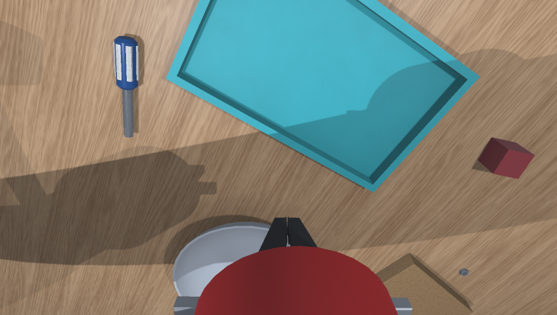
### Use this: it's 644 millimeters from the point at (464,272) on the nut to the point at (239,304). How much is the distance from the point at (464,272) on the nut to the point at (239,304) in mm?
Measured point to point, the point at (464,272) on the nut and the point at (239,304) are 644 millimeters apart.

